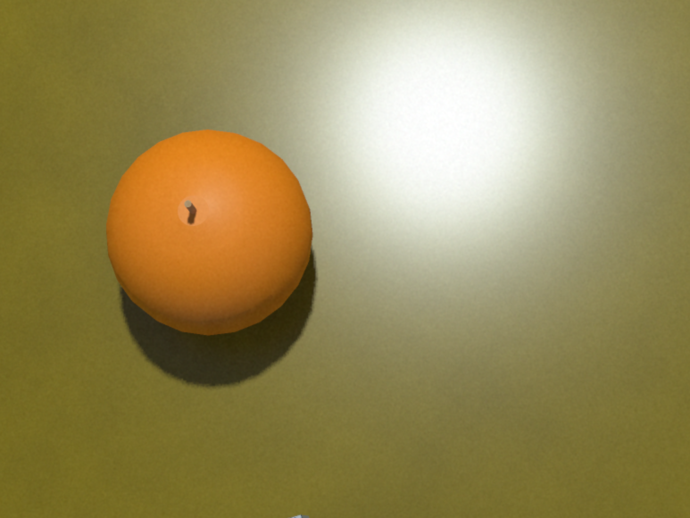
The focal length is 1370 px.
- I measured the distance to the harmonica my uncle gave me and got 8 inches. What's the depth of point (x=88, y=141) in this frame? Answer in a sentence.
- It's roughly 21.9 inches from the lens.
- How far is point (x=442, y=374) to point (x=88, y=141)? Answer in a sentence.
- My estimate is 6.7 inches.
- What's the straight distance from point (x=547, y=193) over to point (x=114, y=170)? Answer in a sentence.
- They're about 6.8 inches apart.
